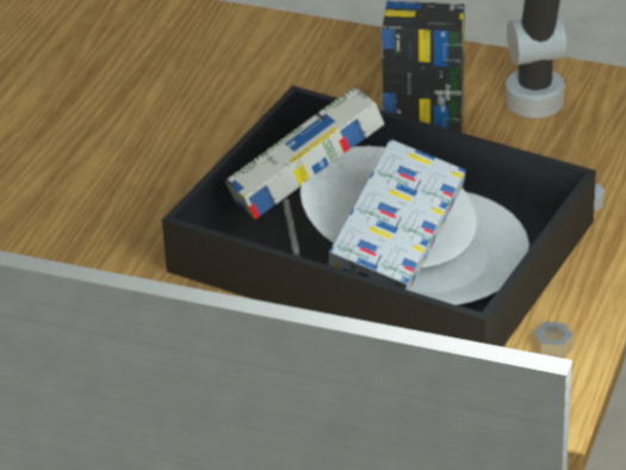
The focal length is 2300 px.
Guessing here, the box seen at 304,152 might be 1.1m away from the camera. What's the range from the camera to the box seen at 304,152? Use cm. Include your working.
Physical size ≈ 5.5 cm
Edge pixels: (291, 132), (319, 171)
Size in pixels = √((319 − 291)² + (171 − 132)²) = 48 px
Depth = focal length × physical size / size in pixels = 2300 × 5.5 / 48 = 263.5 cm
